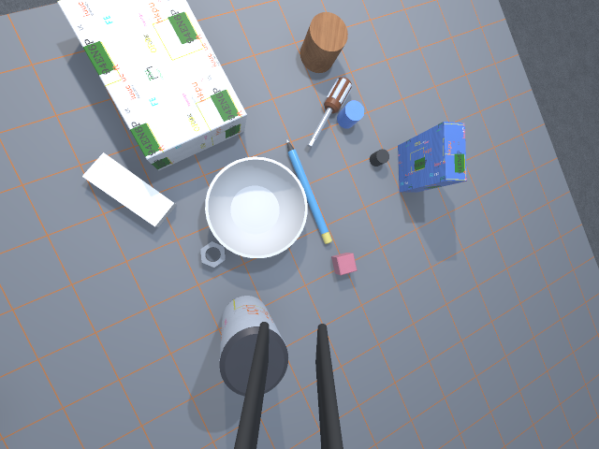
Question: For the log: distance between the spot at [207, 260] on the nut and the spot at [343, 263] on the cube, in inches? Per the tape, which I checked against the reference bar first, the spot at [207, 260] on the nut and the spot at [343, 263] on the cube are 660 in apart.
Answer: 660 in can't be right. It looks like about 6.3 in.

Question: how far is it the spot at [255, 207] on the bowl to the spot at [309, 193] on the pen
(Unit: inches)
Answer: roughly 2.6 in

